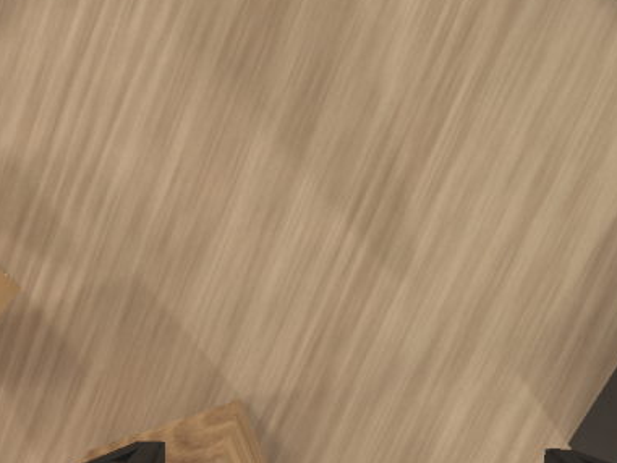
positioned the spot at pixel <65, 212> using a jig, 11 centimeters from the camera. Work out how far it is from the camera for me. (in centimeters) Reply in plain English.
I'll go with the given 11 centimeters.
